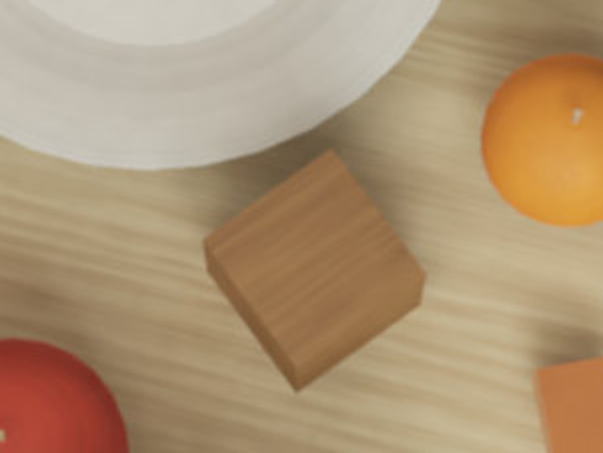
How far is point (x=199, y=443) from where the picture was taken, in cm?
About 105.9 cm
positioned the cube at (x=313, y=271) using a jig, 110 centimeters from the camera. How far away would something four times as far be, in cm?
440 cm
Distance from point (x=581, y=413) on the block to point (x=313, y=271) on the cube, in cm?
About 11.6 cm
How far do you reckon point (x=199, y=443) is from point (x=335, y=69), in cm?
About 15.4 cm
